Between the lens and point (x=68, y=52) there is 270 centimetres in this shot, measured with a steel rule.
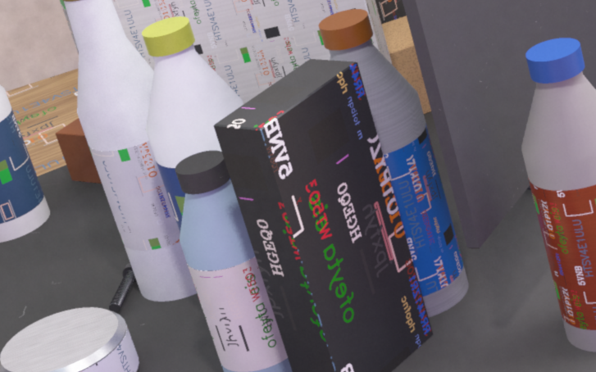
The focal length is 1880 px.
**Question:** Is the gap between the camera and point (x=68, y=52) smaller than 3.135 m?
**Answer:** Yes.

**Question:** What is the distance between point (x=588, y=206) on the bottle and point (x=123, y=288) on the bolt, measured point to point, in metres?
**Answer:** 0.285 m.

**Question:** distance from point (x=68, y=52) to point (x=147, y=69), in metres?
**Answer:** 1.821 m.

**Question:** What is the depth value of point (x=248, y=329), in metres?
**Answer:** 0.815 m.

